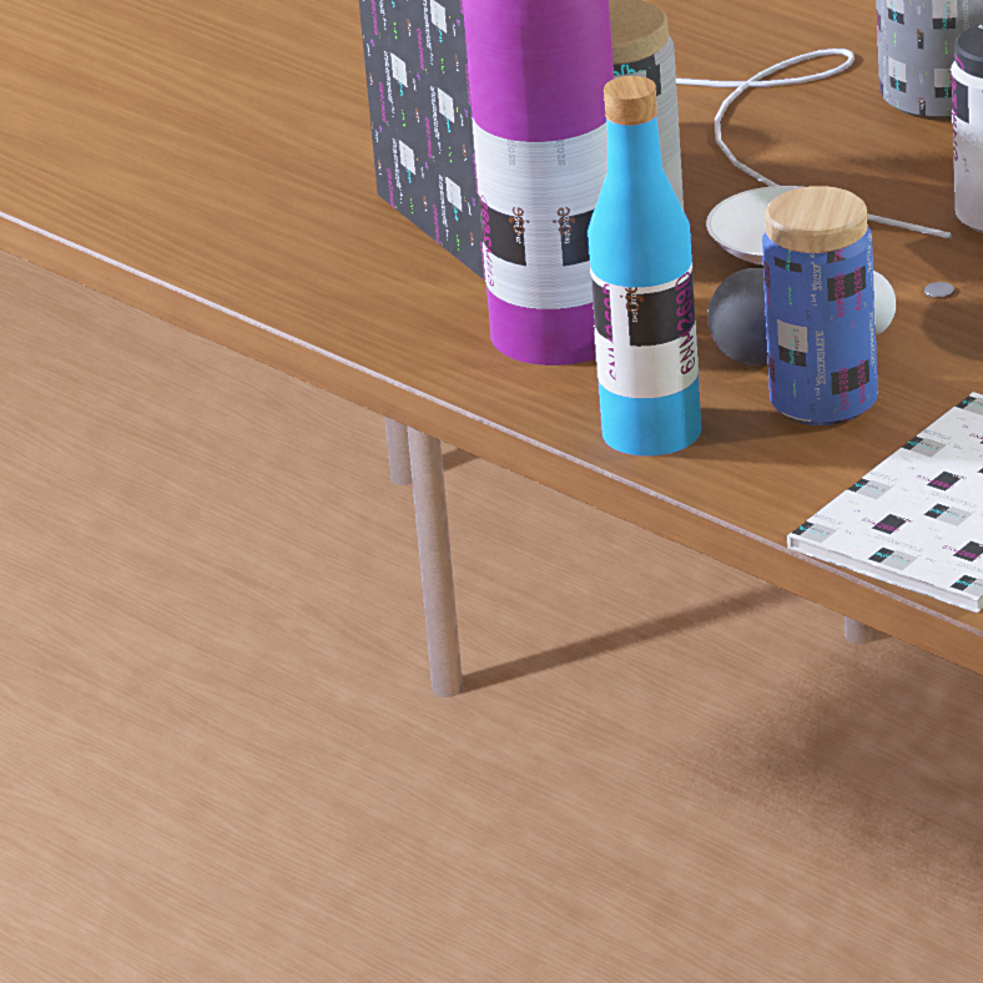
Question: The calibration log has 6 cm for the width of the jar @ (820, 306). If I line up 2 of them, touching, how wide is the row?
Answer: 12 cm

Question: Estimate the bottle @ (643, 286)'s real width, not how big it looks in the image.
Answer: Approx. 6 cm

